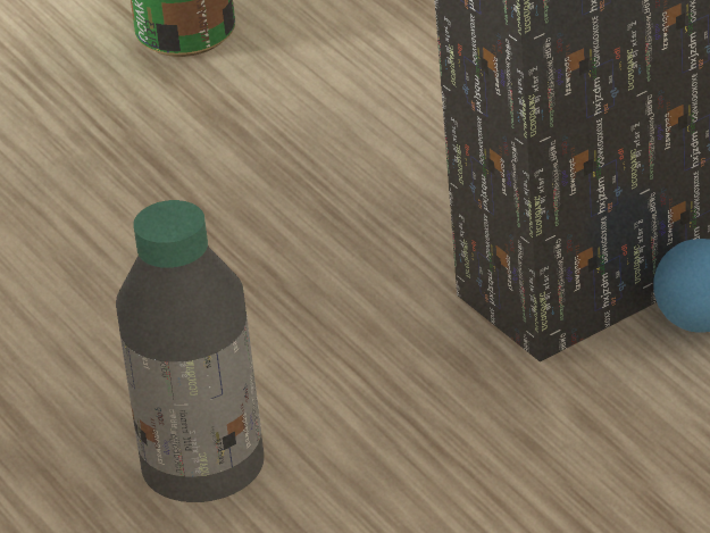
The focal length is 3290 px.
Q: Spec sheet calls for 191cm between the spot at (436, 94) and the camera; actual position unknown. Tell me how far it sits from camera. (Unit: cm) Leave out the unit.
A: 167
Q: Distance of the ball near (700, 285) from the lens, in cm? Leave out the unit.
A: 147
